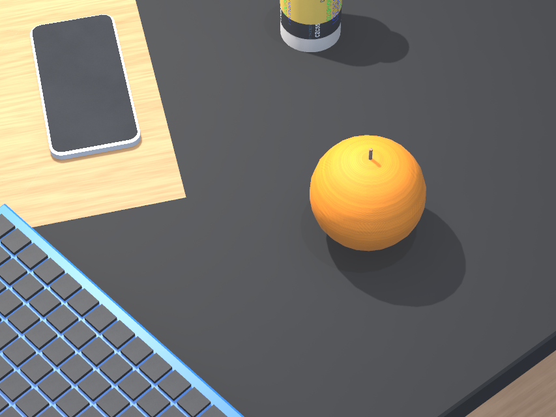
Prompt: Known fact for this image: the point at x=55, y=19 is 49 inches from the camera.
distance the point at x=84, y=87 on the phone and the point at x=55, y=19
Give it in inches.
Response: 4

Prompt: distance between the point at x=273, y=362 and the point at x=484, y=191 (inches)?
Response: 10

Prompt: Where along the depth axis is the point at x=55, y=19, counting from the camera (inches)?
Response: 49

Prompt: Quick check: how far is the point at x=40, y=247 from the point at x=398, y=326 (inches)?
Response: 12

